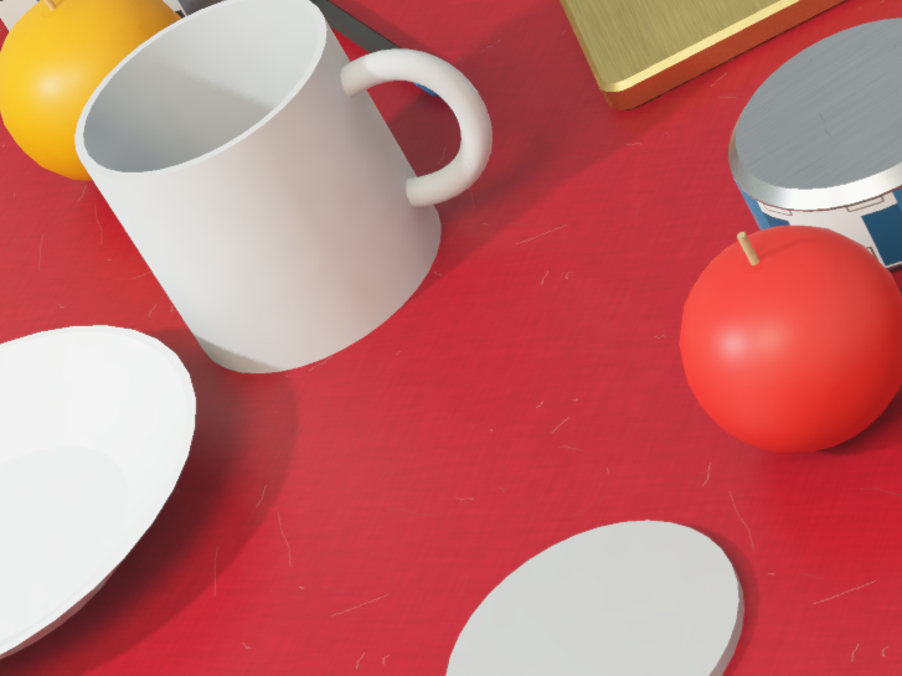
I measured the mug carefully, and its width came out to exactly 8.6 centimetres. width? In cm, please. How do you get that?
True size = 8.6 cm (from the question)
Answer: 8.6 cm
